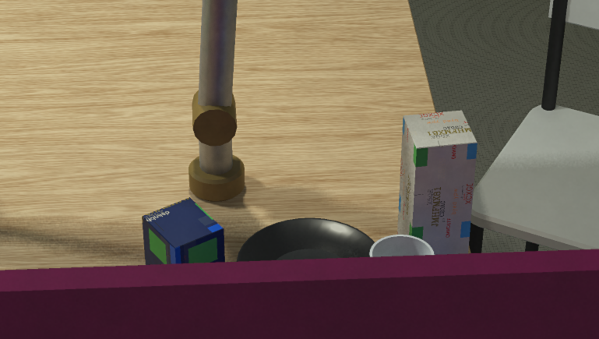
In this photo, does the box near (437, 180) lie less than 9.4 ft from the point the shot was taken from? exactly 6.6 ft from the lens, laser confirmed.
yes
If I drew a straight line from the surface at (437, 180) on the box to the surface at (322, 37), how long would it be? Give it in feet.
2.4 ft
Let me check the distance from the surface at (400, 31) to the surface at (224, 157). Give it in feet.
2 ft
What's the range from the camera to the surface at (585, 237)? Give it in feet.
9.9 ft
